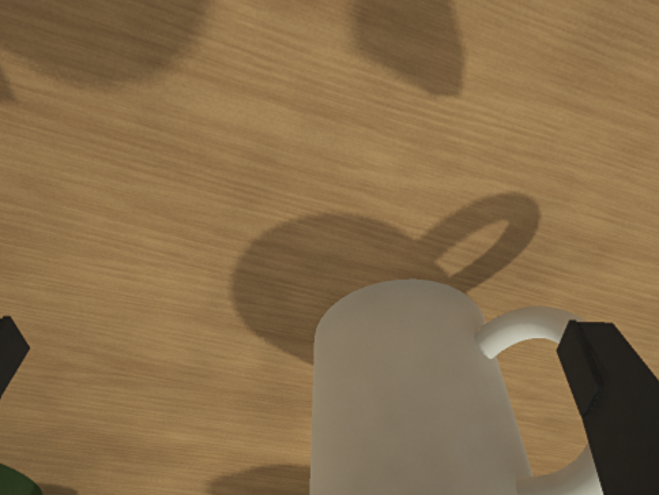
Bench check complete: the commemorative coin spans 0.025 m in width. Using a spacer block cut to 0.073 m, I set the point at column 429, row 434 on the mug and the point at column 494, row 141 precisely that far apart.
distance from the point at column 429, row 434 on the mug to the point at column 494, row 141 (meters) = 0.073
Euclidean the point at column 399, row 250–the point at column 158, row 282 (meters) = 0.073
